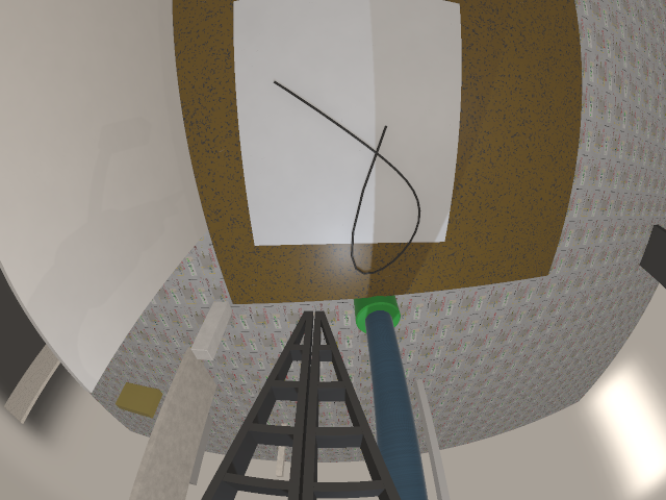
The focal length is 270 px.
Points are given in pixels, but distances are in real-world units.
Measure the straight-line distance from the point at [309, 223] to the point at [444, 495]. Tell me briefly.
2074 mm or so.
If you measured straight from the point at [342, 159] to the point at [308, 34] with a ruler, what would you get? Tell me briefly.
Somewhere around 196 mm.
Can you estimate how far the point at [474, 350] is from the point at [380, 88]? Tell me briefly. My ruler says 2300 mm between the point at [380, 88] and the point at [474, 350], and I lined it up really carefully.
It's 2300 mm, as stated.
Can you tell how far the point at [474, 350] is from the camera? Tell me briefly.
The camera is 2013 mm from the point at [474, 350].
